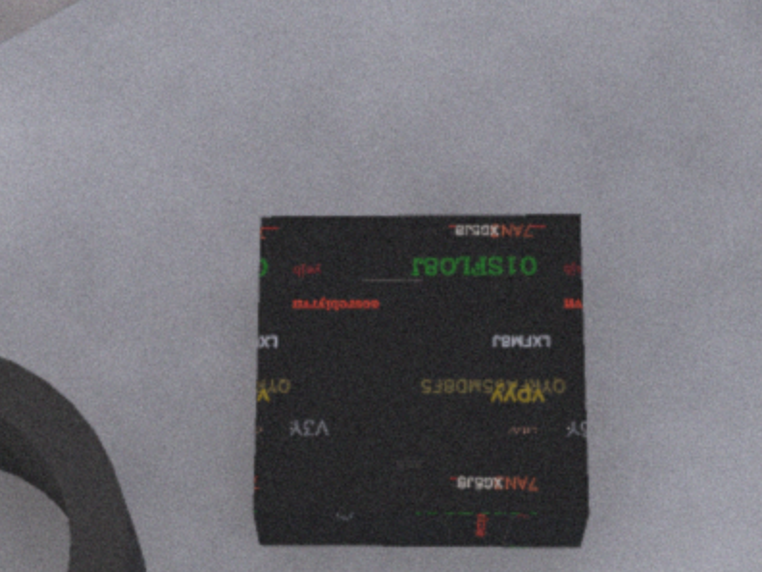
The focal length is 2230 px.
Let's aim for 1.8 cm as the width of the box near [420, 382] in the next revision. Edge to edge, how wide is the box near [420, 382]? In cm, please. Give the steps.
Distance ≈ 53.3 cm
Edges: (256, 381), (584, 381)
Span in pixels = 584 - 256 = 328 px
Actual span = distance · span in pixels / focal length = 53.3 · 328 / 2230 = 7.8 cm
